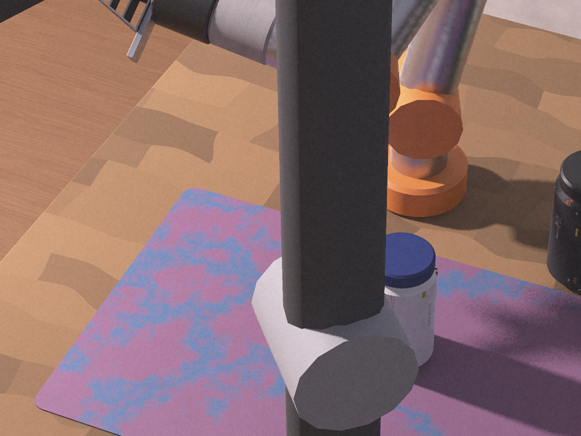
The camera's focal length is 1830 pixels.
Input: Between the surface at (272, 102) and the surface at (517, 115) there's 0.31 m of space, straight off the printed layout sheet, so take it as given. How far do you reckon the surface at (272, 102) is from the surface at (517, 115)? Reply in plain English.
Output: It's 0.31 m.
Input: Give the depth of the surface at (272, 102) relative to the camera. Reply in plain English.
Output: 2.33 m.
